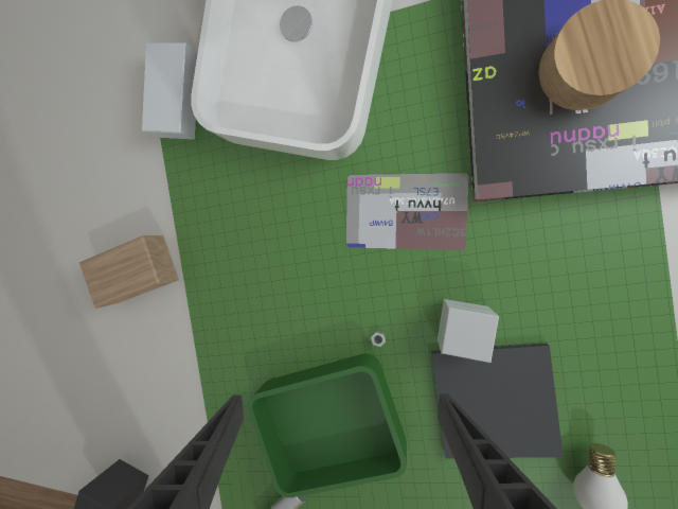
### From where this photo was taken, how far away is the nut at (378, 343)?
It's about 25.3 centimetres away.

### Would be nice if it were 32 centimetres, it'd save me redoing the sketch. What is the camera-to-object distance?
Approximately 25.3 centimetres.

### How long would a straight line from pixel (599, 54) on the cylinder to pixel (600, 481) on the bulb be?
approx 25.3 centimetres

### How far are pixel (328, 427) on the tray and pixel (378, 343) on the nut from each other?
About 8 centimetres.

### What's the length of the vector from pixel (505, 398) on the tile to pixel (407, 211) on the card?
14.7 centimetres

